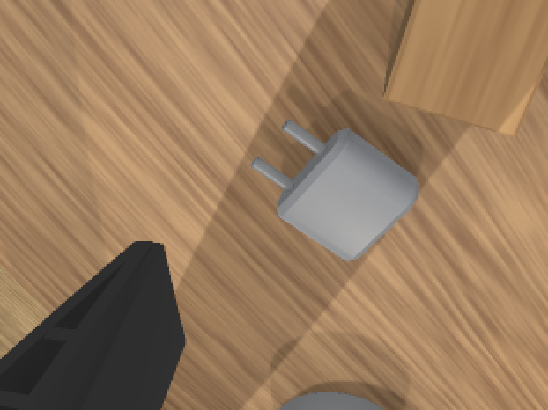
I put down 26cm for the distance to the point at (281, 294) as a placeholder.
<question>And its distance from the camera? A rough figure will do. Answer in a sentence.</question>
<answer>Seen from the camera, the point at (281, 294) lies at a depth of 29cm.</answer>
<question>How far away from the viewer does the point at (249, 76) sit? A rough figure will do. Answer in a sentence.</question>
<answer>The camera is separated from the point at (249, 76) by 23cm.</answer>
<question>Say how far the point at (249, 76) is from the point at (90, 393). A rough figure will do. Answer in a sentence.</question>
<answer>The straight-line distance between the point at (249, 76) and the point at (90, 393) is 18cm.</answer>
